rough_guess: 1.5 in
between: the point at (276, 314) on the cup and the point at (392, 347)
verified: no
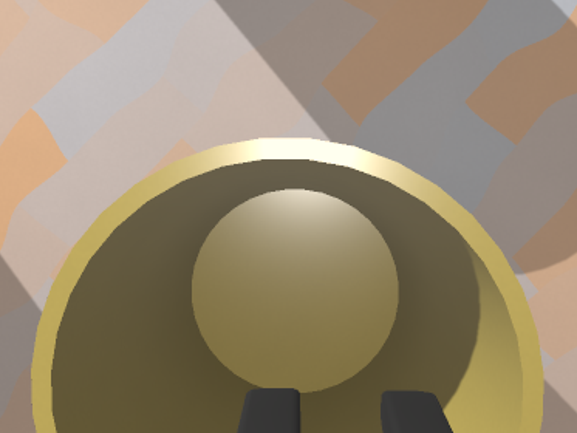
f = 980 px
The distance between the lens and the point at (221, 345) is 8.8 in.
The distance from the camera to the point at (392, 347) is 8.5 in.
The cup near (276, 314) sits 8.7 in from the camera.
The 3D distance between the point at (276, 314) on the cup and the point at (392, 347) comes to 1.1 in.
